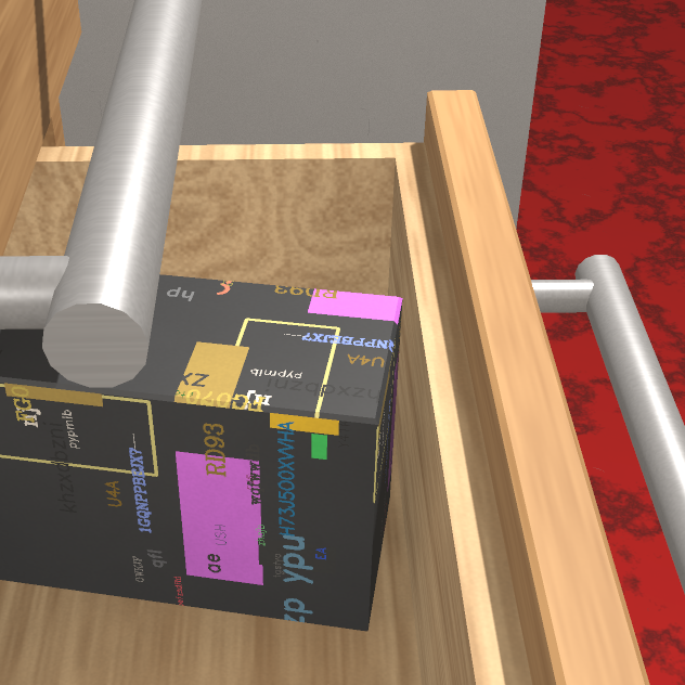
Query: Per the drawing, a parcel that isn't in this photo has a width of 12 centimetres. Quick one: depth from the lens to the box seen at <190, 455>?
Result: 22.4 centimetres.
